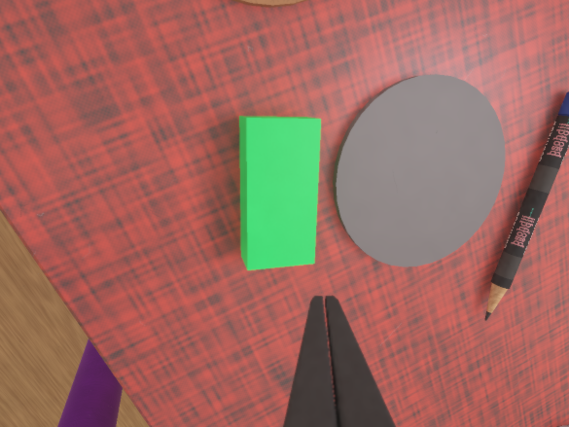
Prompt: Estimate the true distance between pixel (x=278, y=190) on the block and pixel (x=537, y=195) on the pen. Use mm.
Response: ~147 mm

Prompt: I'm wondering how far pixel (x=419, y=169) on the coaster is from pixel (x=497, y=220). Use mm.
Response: ~65 mm

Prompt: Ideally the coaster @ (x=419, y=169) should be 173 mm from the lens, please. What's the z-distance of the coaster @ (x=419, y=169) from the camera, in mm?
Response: ~183 mm

